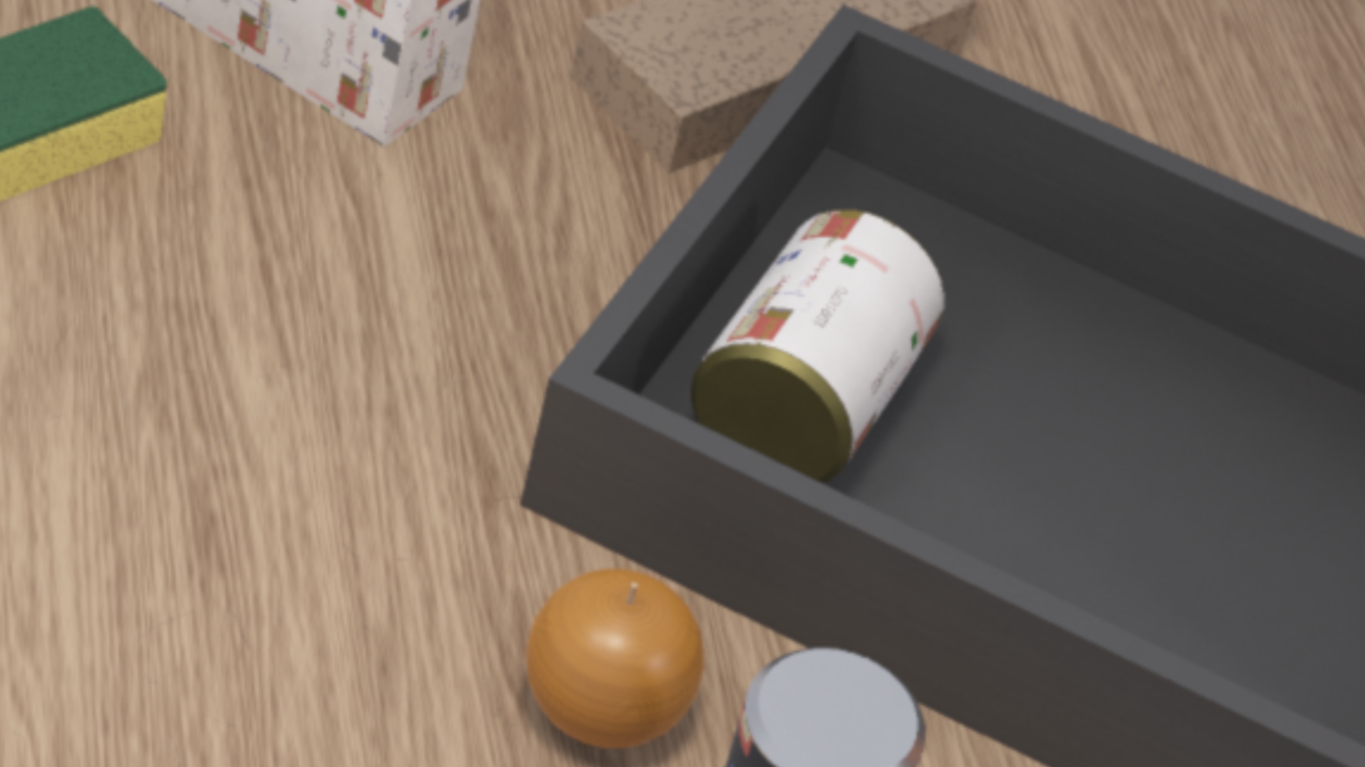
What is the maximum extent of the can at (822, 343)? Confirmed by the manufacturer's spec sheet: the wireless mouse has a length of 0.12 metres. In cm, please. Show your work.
Distance ~ 157.1 cm
Opposite edges: (751, 447), (896, 229)
Size in the image = sqrt((896 - 751)**2 + (447 - 229)**2) = 262 px
Focal length ~ 3710 px
Real size = distance * size in the image / focal length = 157.1 * 262 / 3710 = 11.1 cm
